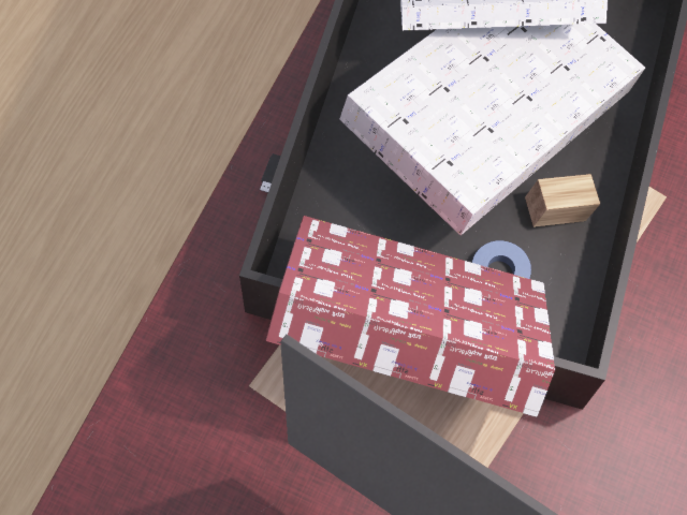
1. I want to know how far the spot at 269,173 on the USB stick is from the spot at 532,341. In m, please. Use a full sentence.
Taking depth into account, the spot at 269,173 on the USB stick and the spot at 532,341 are 0.41 meters apart.
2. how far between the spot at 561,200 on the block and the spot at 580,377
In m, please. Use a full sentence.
The spot at 561,200 on the block and the spot at 580,377 are 0.23 meters apart.
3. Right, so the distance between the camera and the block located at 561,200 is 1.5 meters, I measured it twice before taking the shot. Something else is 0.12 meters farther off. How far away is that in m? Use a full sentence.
It works out to 1.62 meters.
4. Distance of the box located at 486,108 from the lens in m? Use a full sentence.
The distance between the lens and the box located at 486,108 is 1.46 meters.
